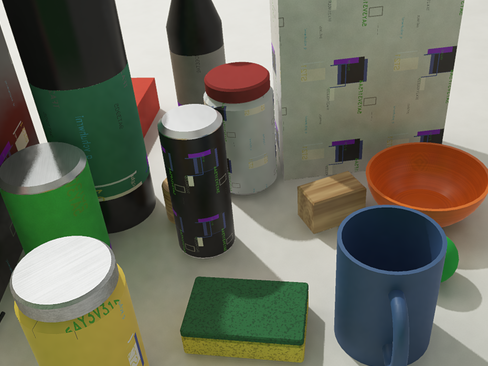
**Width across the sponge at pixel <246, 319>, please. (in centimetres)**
6.2

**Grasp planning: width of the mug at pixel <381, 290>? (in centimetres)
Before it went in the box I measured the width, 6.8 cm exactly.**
6.8

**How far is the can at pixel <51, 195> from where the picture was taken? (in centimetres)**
45.8

